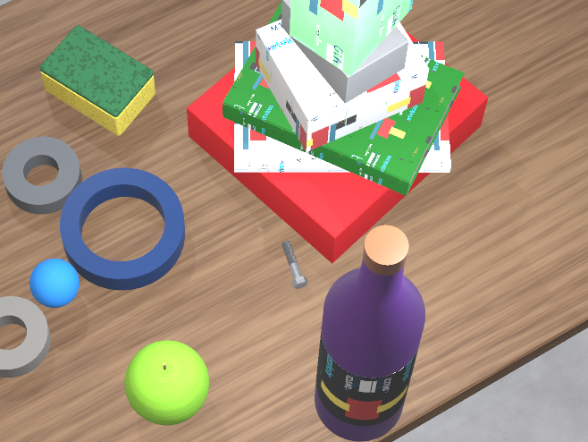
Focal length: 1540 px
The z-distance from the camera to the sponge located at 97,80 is 140 centimetres.
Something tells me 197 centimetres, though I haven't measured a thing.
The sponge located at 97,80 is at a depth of 140 centimetres.
